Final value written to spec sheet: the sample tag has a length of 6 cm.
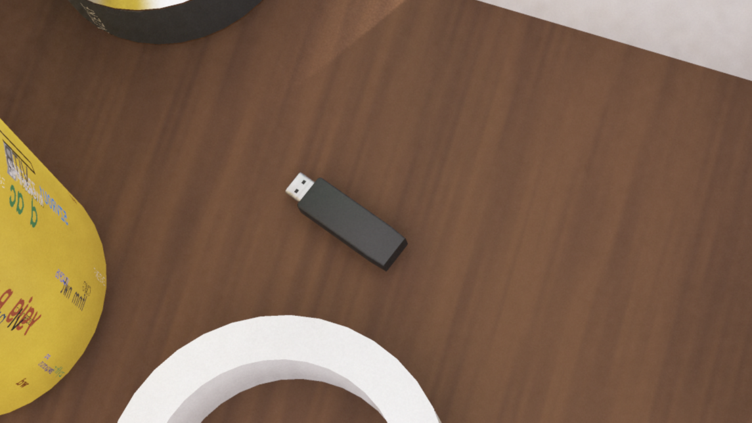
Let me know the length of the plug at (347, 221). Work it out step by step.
Distance ≈ 56.2 cm
Edge pixels: (292, 181), (398, 256)
Size in the image = √((398 - 292)² + (256 - 181)²) = 130 px
Focal length ≈ 1800 px
Physical size = distance · size in the image / focal length = 56.2 · 130 / 1800 = 4.1 cm
